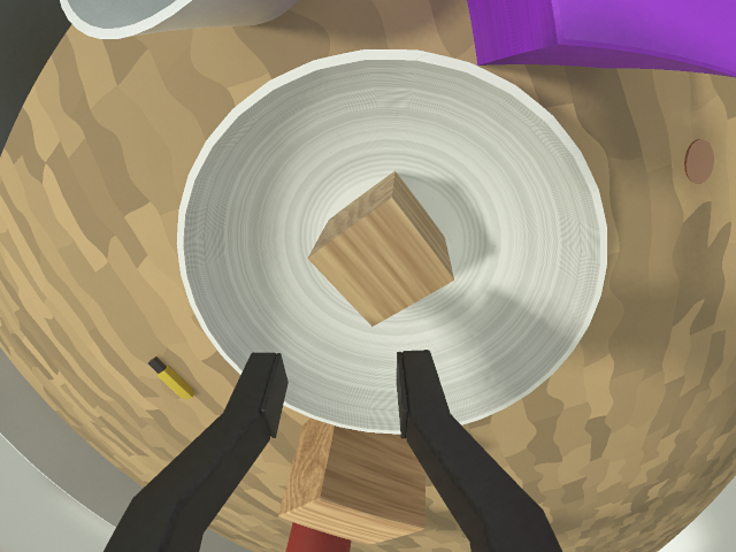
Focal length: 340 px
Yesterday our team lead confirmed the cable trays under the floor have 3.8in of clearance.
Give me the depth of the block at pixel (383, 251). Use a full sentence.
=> In camera coordinates, the block at pixel (383, 251) has a depth of 4.6in.
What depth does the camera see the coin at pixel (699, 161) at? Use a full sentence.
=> The distance between the lens and the coin at pixel (699, 161) is 4.5in.
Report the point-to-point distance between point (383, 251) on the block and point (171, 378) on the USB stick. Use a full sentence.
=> Between point (383, 251) on the block and point (171, 378) on the USB stick, the distance is 8.5in.
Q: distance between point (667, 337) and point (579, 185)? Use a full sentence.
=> The segment joining point (667, 337) and point (579, 185) has a length of 7in.
